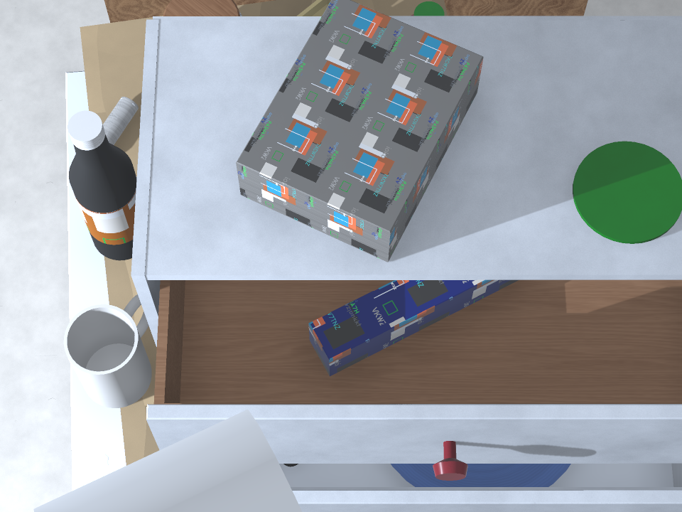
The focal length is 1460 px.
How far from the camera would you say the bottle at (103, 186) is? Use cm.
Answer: 132.7
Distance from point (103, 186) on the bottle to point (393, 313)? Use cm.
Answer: 30
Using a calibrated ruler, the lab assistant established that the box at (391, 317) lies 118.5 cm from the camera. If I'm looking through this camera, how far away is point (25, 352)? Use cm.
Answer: 234.4
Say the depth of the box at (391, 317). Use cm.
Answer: 118.5
